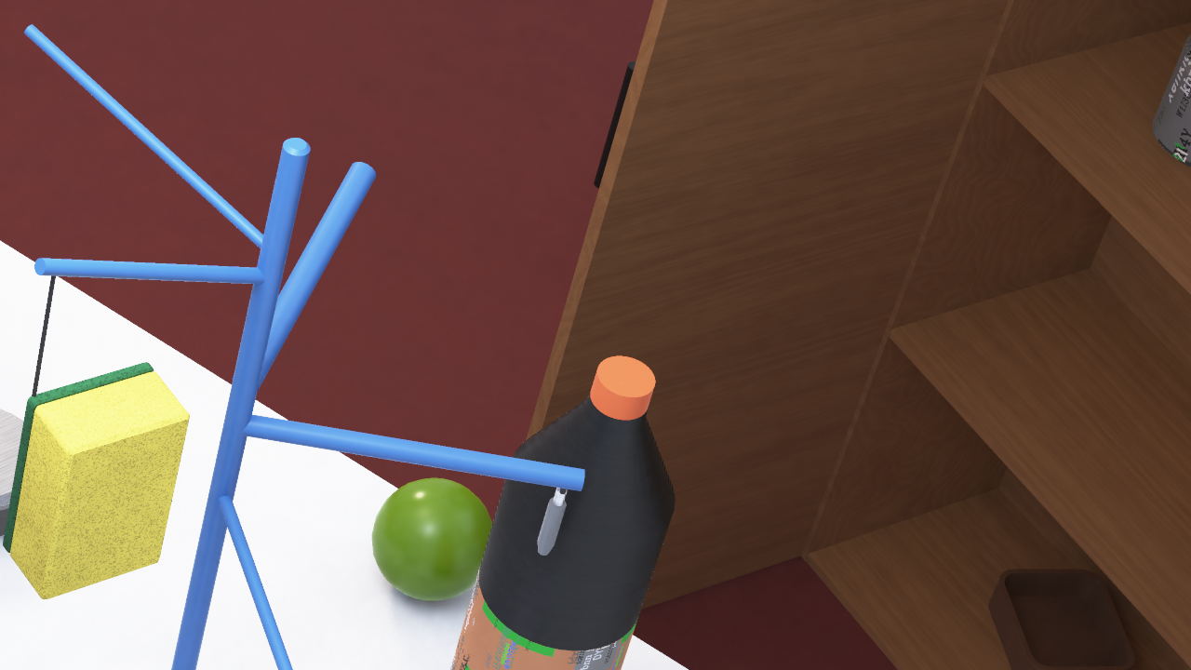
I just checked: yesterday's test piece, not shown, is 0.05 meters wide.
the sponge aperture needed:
0.07 meters.
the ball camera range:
2.05 meters.
